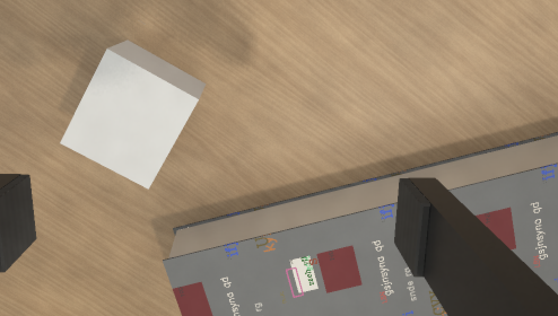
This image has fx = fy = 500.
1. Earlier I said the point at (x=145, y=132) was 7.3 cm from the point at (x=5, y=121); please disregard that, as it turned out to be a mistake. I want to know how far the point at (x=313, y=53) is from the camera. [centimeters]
24.8
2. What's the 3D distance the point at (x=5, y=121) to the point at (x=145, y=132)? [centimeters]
8.8
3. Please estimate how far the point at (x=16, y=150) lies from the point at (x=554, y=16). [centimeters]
27.6
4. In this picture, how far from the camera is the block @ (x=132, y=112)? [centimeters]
21.4
